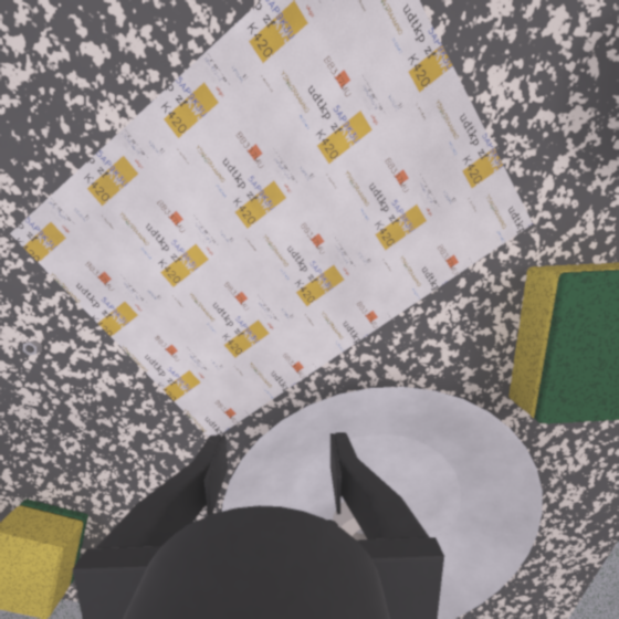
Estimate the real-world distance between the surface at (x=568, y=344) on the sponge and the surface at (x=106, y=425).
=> Around 35 centimeters, point to point.
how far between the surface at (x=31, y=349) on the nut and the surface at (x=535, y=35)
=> The distance is about 40.3 centimeters.
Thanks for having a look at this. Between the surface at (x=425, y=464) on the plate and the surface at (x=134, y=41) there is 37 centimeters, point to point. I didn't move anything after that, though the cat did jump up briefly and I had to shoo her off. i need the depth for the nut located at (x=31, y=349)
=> 22.6 centimeters from the camera.
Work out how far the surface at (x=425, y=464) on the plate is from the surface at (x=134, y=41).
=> Based on your figure, 37 centimeters.
